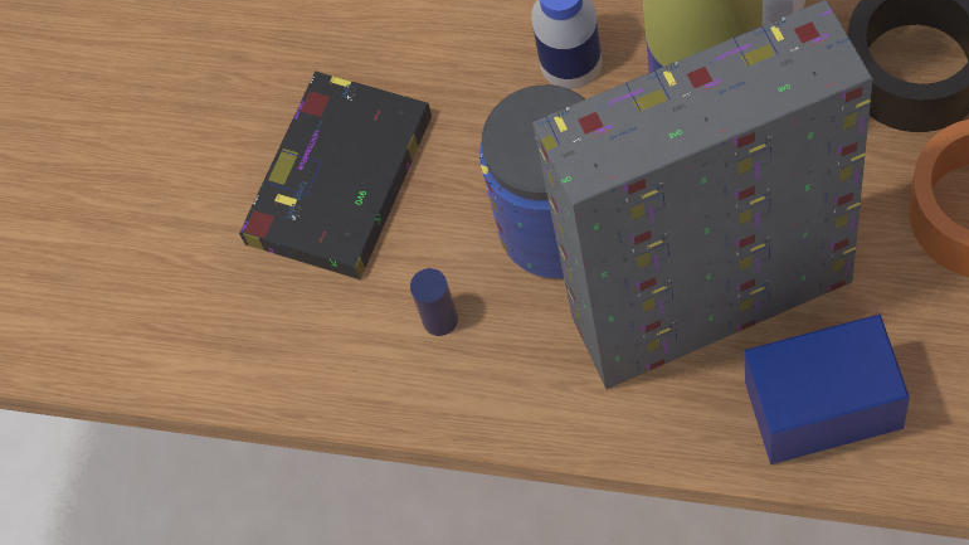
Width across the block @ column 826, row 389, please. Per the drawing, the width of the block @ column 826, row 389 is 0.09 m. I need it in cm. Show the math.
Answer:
Real span = 9.0 cm (given)
Answer: 9.0 cm
